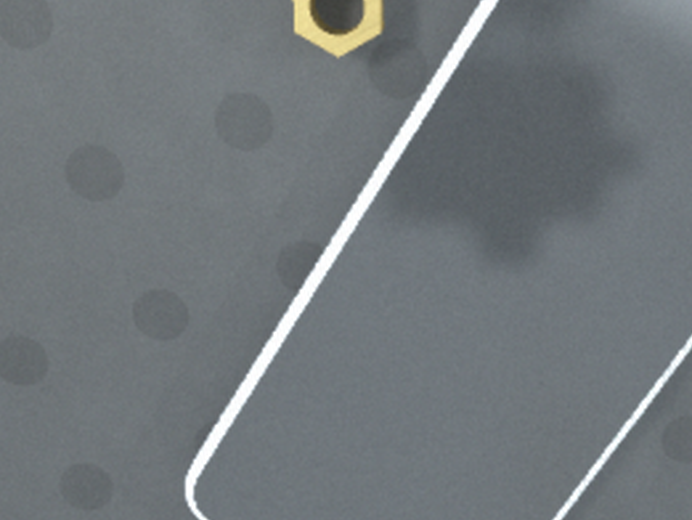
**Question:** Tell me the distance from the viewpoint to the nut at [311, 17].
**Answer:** 0.198m or so.

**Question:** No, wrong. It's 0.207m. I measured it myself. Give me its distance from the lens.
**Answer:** 0.207m from the camera.

